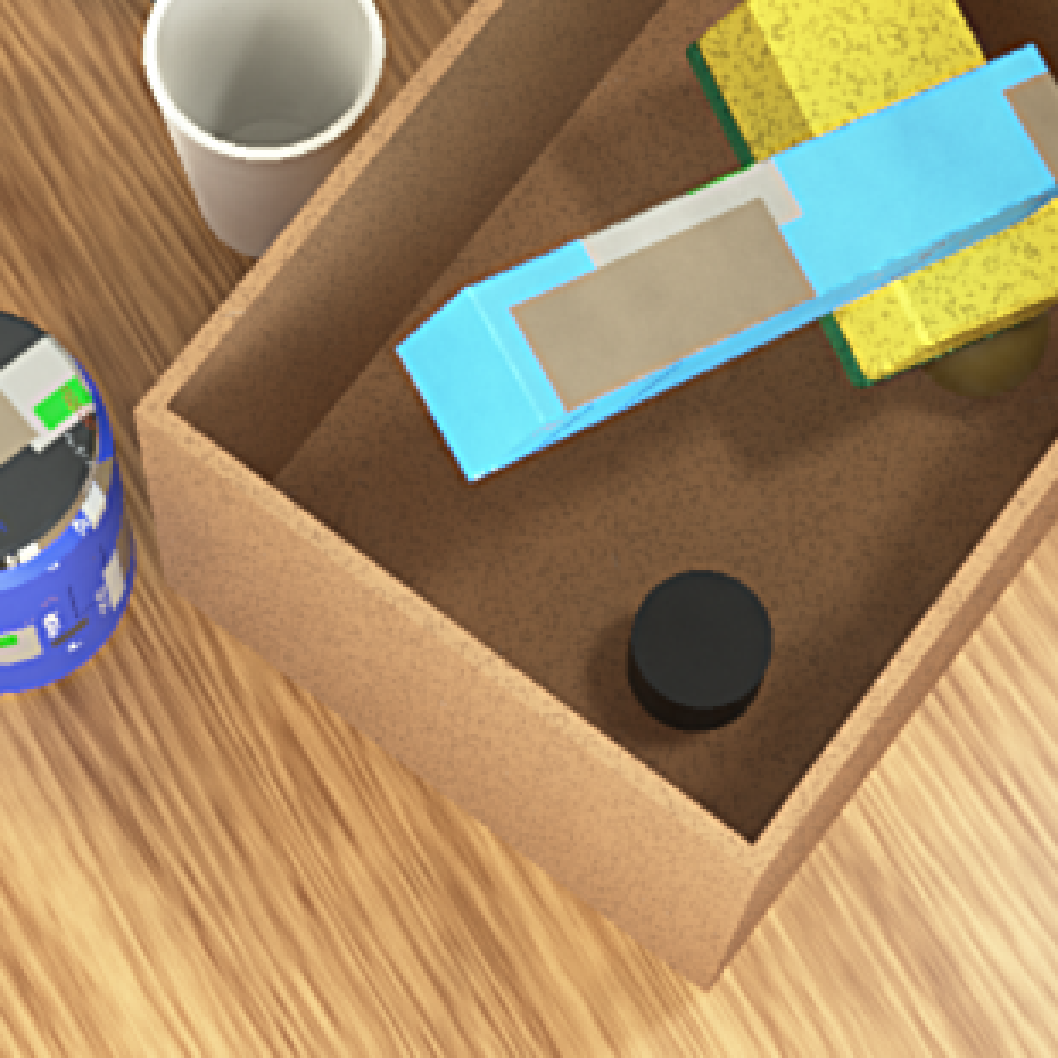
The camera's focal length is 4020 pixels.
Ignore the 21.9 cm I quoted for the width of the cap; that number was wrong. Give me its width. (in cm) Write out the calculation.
Depth ≈ 116.2 cm
Endpoints: (632, 629), (761, 672)
Size in pixels = √((761 - 632)² + (672 - 629)²) = 136 px
True size = depth · size in pixels / focal length = 116.2 · 136 / 4020 = 3.9 cm
